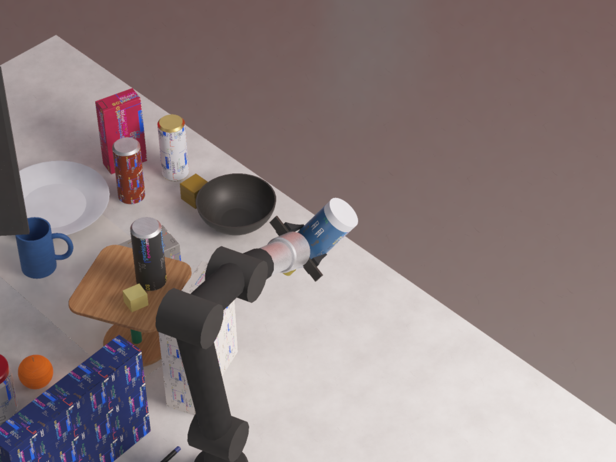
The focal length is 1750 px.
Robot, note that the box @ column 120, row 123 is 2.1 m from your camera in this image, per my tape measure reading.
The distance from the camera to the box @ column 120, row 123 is 2.1 m.
